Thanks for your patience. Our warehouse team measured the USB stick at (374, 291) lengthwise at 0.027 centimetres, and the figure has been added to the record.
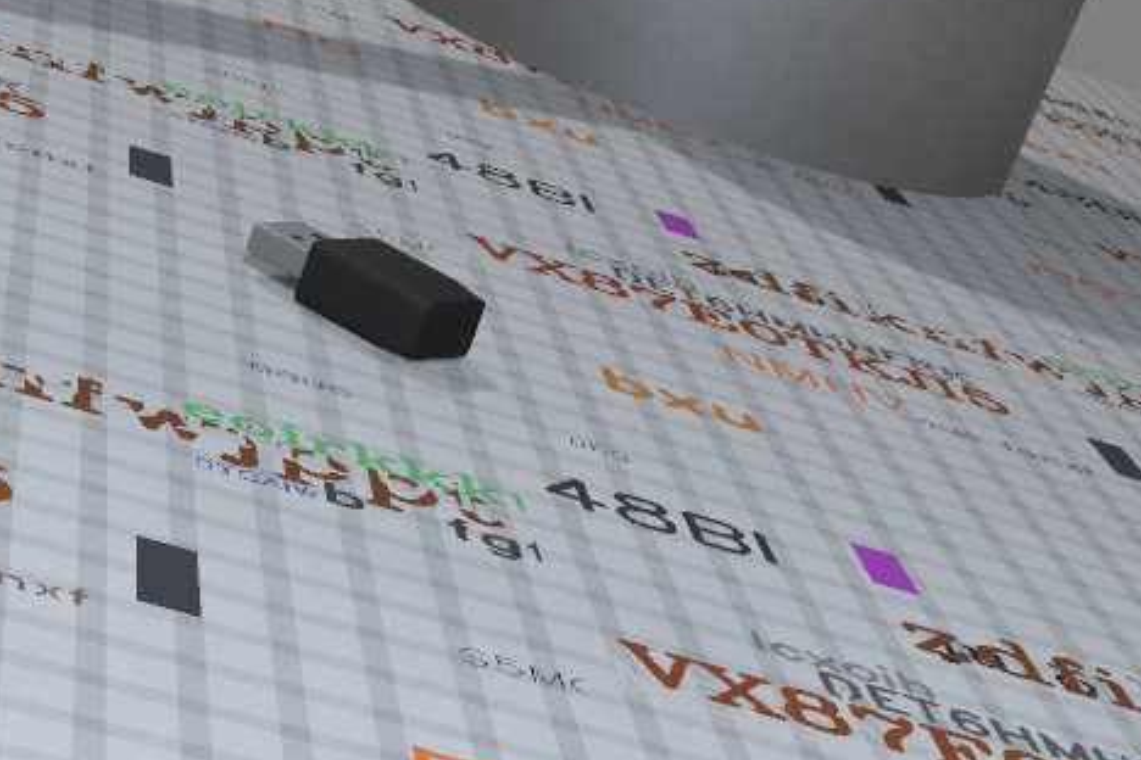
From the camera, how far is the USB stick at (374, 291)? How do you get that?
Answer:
0.027 centimetres can't be right, so I'll go by the picture.
True size ~ 3.6 cm
Edges: (254, 226), (471, 342)
Apparent size = sqrt((471 - 254)**2 + (342 - 226)**2) = 246 px
Focal length ~ 3190 px
Depth = focal length * true size / apparent size = 3190 * 3.6 / 246 = 46.7 cm
